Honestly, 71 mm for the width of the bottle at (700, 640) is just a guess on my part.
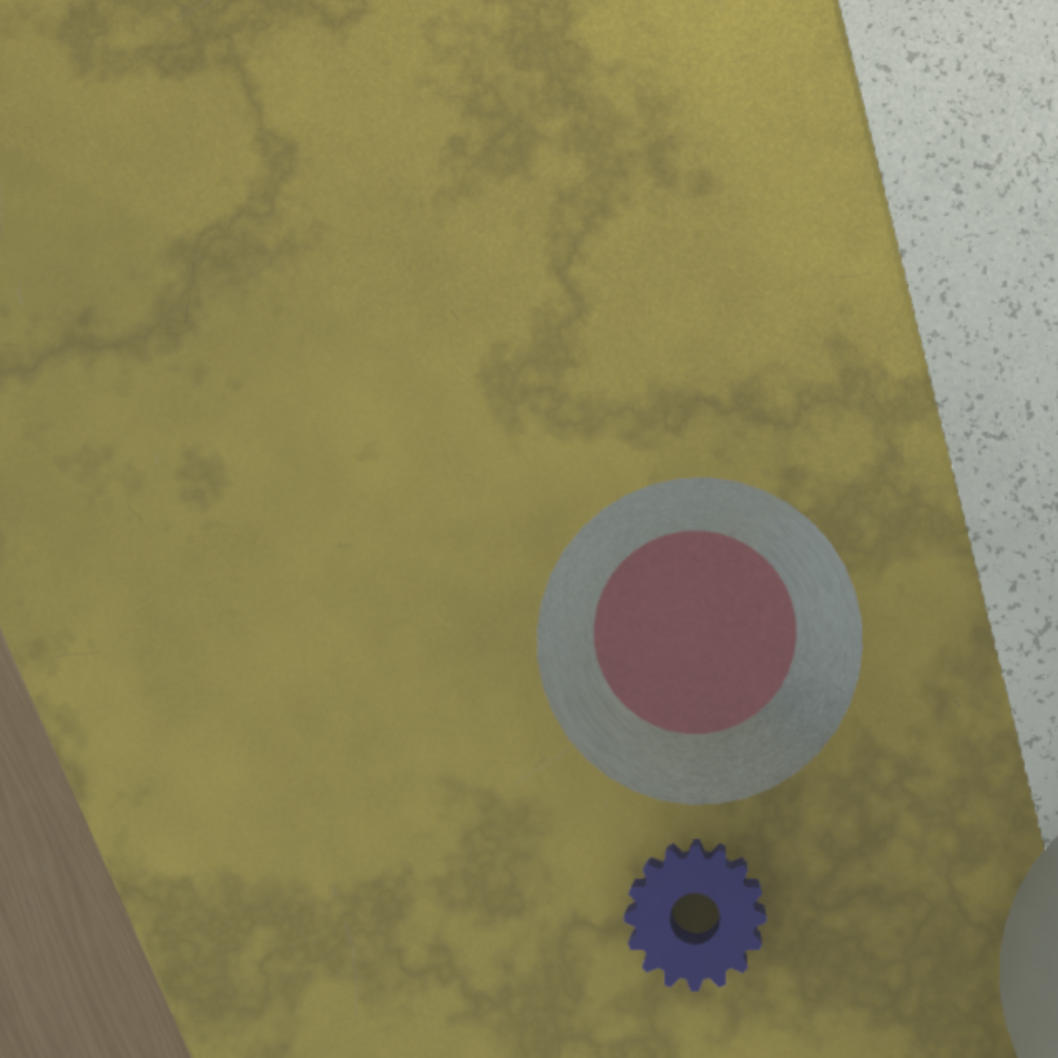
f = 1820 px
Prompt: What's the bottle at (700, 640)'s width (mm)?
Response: 55

